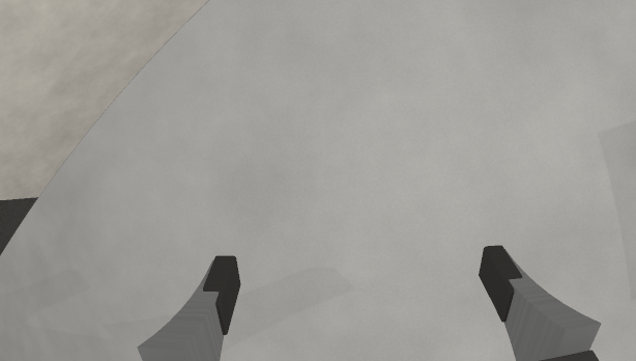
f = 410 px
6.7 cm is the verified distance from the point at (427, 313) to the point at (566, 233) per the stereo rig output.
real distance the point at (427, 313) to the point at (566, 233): 6.7 cm
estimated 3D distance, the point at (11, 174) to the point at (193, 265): 65.4 cm
